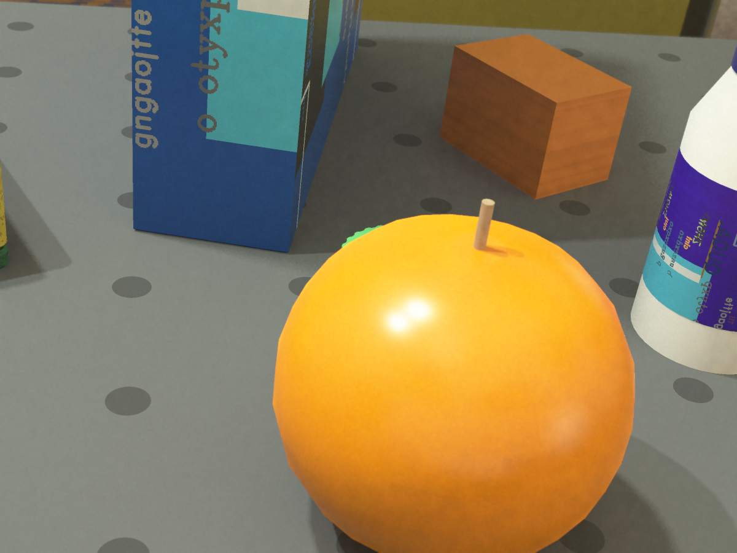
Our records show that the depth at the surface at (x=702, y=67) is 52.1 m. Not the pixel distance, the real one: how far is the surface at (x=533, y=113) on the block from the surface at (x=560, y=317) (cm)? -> Straight line: 18.6 cm.
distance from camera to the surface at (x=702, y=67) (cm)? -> Roughly 52.1 cm. The 52.1 m figure must have the wrong number or unit.
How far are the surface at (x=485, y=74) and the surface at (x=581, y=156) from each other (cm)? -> Around 4.6 cm, point to point.
